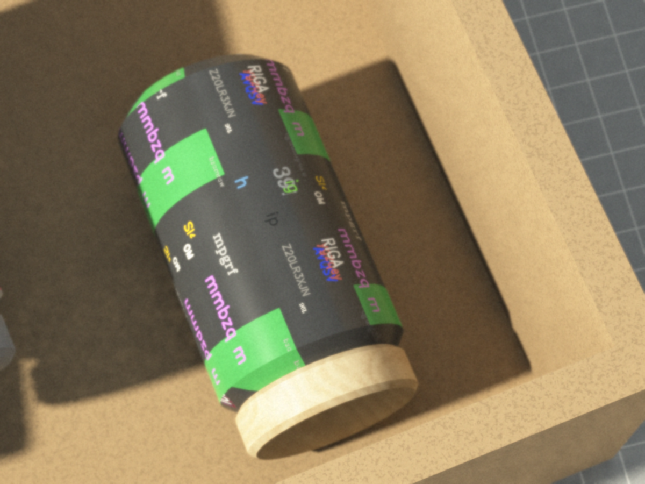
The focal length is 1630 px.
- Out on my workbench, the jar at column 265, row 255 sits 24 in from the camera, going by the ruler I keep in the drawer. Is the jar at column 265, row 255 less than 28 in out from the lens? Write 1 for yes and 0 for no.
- 1
